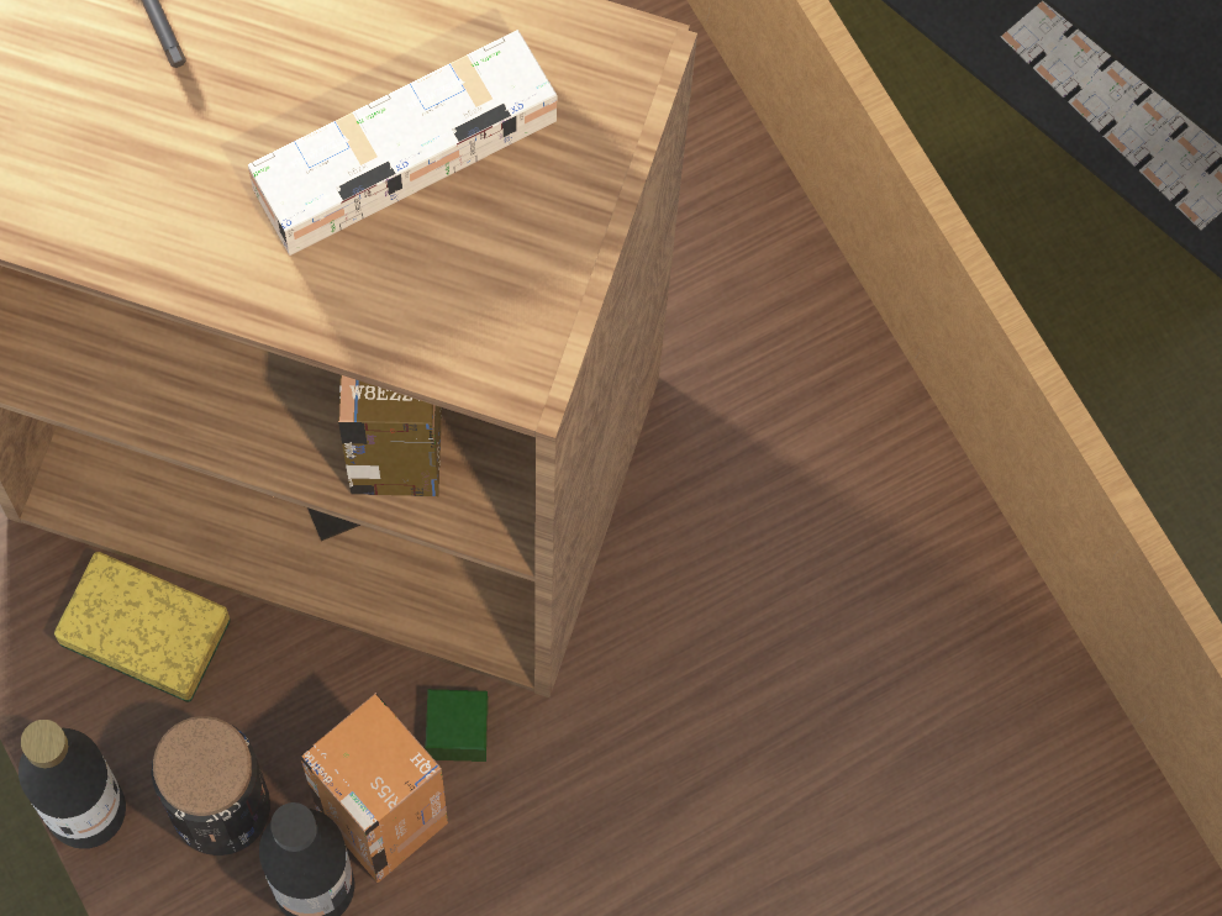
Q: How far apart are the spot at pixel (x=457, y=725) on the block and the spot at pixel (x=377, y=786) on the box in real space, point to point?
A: Roughly 0.18m in a straight line.
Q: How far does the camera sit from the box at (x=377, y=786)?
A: Approximately 2.3m.
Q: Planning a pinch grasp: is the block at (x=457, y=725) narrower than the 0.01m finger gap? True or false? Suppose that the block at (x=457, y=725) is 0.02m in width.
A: False.
